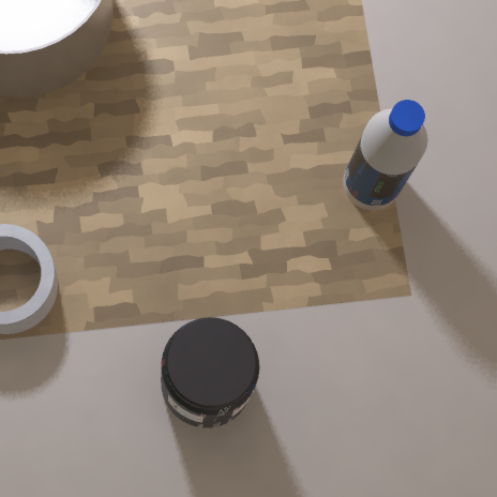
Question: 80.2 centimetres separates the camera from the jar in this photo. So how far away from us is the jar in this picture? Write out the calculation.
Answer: Distance from the camera = 80.2 cm, as given
Answer: 80.2 cm
